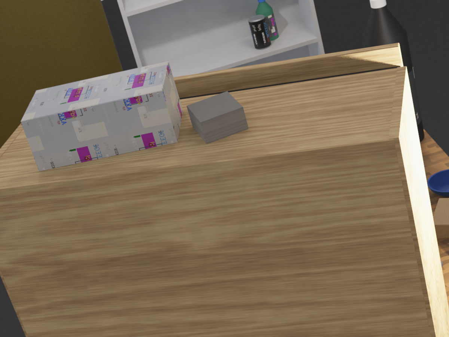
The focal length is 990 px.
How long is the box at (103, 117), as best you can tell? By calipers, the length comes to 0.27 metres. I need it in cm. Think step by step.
Physical size = 27.0 cm, as given
No estimate is needed, so the answer is 27.0 cm.
